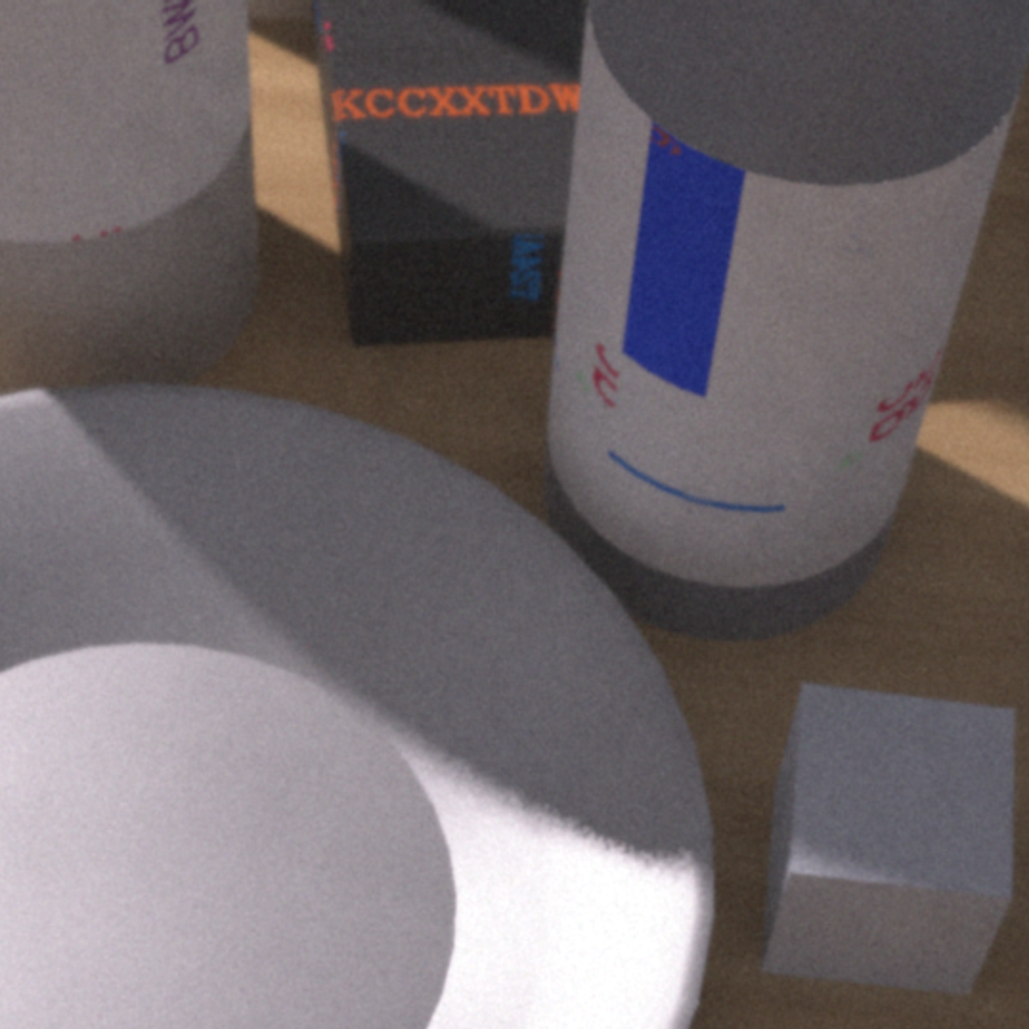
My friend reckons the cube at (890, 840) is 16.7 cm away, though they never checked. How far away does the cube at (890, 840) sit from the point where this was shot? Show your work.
Real size: about 3.3 cm
Edges: (772, 826), (1009, 853)
Size in the image = sqrt((1009 - 772)^2 + (853 - 826)^2) = 239 px
Focal length: about 2570 px
Depth = focal length * real size / size in the image = 2570 * 3.3 / 239 = 35.5 cm
